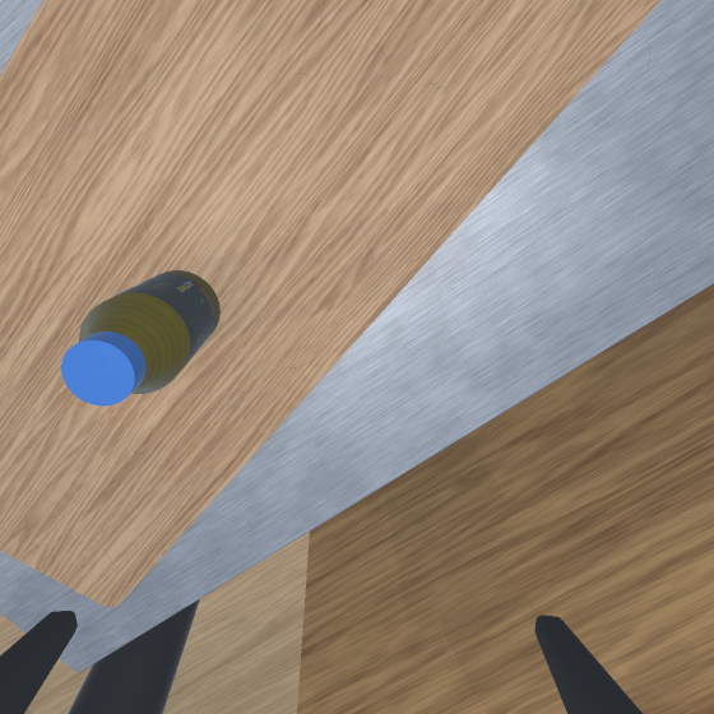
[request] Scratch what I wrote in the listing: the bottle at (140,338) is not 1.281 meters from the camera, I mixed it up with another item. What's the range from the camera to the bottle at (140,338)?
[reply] 0.215 meters
